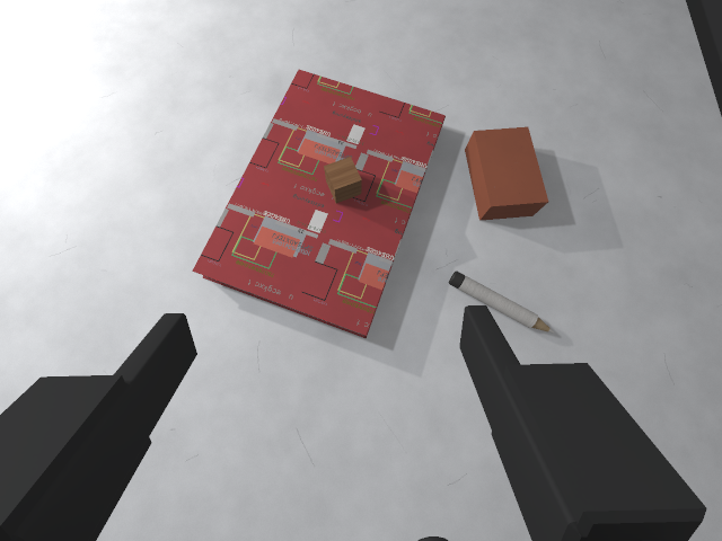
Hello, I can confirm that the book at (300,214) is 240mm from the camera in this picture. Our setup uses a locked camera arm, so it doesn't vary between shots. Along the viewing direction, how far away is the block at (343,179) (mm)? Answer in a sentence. Seen from the camera, the block at (343,179) lies at a depth of 227mm.
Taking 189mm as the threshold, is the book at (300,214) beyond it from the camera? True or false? True.
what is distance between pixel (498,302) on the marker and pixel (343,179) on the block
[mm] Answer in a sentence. Going straight from pixel (498,302) on the marker to pixel (343,179) on the block covers 127mm.
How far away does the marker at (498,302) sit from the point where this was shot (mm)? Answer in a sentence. The camera is separated from the marker at (498,302) by 232mm.
